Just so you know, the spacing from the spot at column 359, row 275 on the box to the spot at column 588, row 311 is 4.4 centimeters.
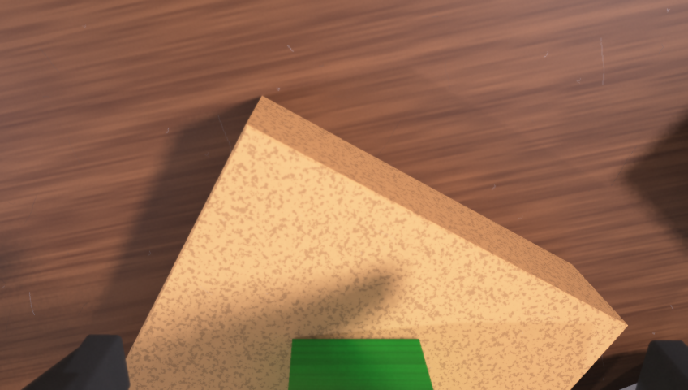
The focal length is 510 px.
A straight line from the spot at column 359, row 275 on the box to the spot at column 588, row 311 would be 4.4 centimeters long.
